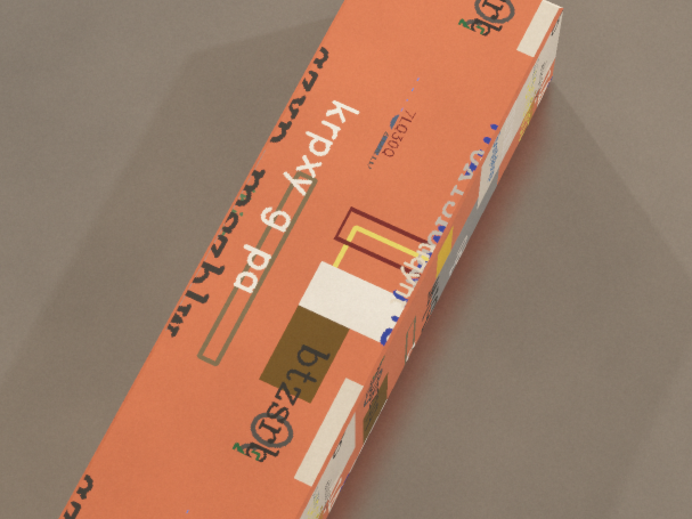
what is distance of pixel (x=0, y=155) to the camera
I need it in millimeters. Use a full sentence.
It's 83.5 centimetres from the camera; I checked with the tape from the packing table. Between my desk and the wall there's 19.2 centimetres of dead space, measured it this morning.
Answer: The camera is separated from pixel (x=0, y=155) by 835 mm.
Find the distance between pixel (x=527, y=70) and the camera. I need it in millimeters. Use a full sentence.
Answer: Seen from the camera, pixel (x=527, y=70) lies at a depth of 790 mm.
